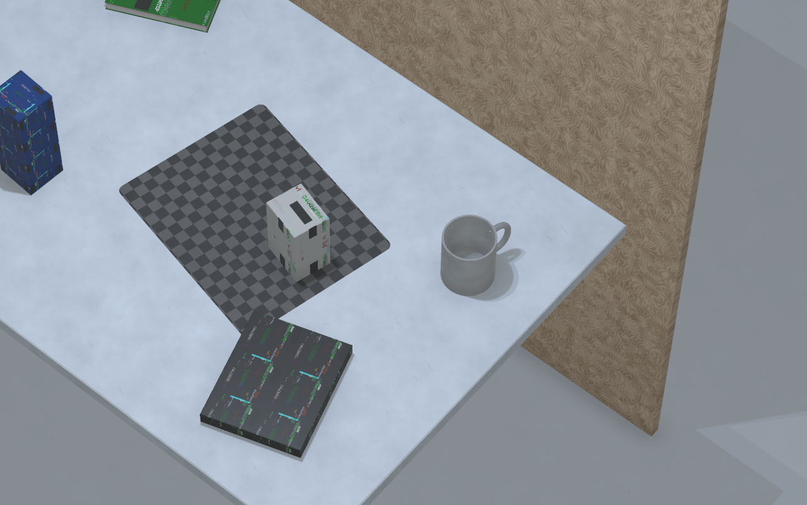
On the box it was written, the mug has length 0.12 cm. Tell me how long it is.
Roughly 0.12 m. The 0.12 cm figure must have the wrong number or unit.
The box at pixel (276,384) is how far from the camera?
Roughly 4.28 m.
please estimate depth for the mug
It's about 4.44 m away.
